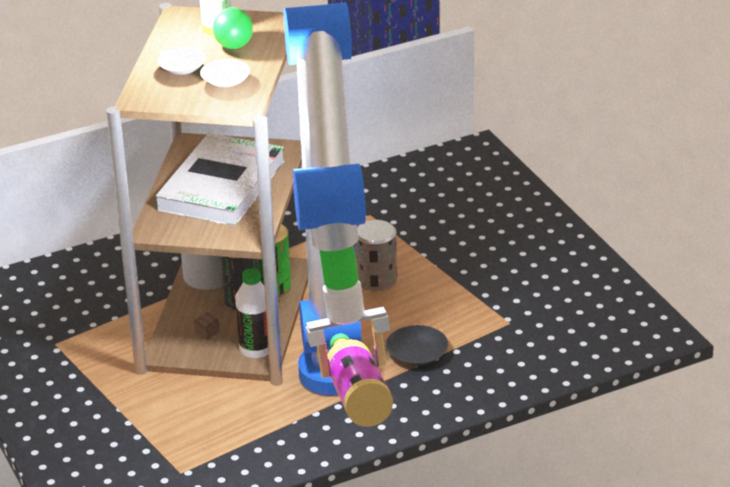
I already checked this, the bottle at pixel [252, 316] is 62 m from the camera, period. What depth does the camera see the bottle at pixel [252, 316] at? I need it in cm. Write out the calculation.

62 m can't be right, so I'll go by the picture.
Real size ≈ 5.0 cm
Opposite edges: (236, 314), (266, 312)
Size in the image = √((266 - 236)² + (314 - 312)²) = 30 px
Focal length ≈ 2140 px
Depth = focal length × real size / size in the image = 2140 × 5.0 / 30 = 356.7 cm
